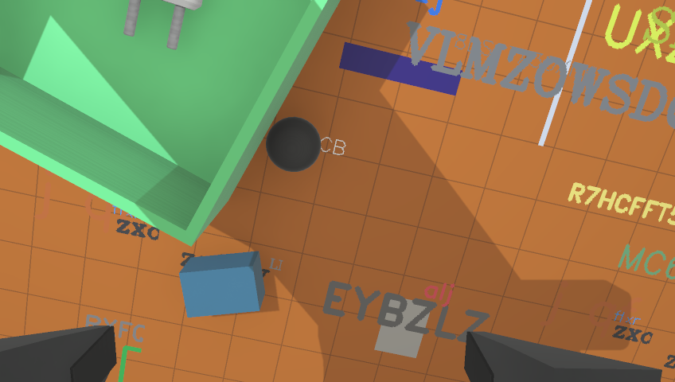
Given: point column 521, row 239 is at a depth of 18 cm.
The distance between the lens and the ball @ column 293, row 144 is 15 cm.
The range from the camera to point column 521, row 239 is 18 cm.
